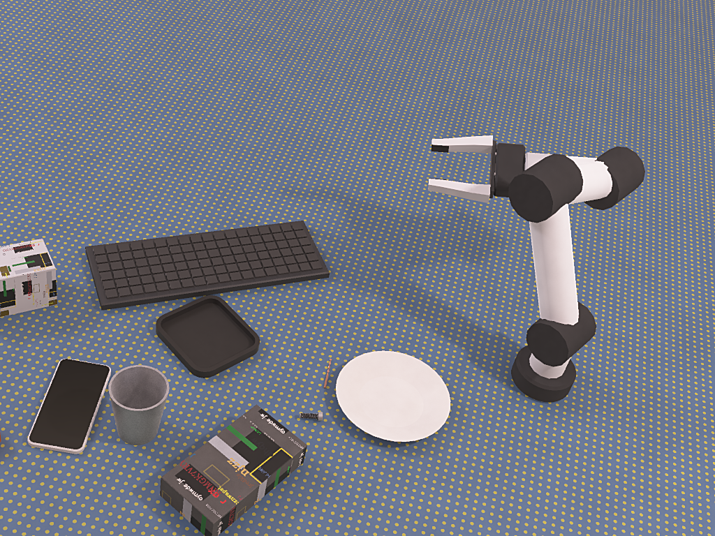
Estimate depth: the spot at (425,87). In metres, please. 2.1
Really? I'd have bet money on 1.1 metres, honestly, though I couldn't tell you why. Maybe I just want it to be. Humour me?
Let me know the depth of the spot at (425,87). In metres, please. 2.1
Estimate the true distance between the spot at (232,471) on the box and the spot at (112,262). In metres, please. 0.4
